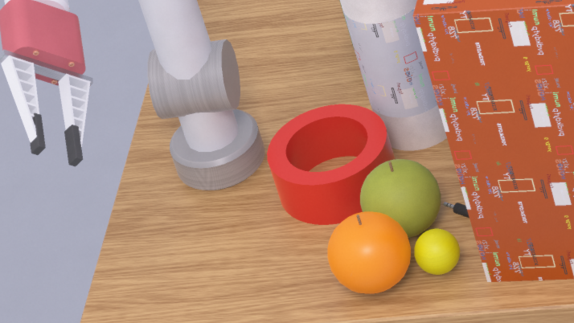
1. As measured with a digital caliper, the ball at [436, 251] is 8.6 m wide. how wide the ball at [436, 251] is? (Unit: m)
Roughly 0.04 m. The 8.6 m figure must have the wrong number or unit.
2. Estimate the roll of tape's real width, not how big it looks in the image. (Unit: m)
about 0.11 m
